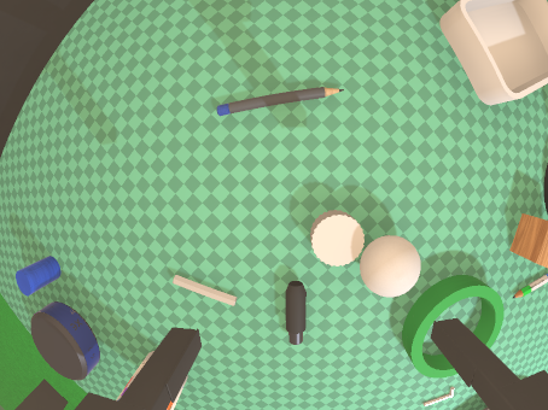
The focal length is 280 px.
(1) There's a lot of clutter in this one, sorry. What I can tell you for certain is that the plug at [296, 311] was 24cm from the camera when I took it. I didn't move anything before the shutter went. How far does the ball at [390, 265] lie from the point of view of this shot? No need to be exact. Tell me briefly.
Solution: 20cm.
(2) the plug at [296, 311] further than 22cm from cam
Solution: yes
